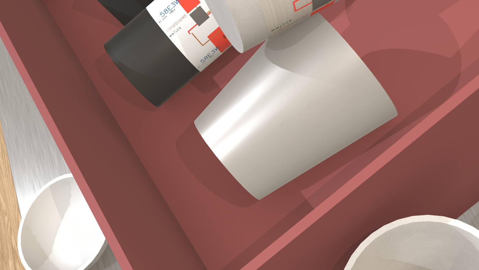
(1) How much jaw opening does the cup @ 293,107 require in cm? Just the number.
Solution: 9.7
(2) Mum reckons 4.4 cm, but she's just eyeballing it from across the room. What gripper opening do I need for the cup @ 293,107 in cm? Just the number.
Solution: 9.7
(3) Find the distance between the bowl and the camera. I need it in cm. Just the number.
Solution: 50.9
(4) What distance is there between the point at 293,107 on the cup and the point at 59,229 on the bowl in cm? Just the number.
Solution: 22.6
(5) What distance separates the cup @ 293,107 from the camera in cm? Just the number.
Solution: 37.8
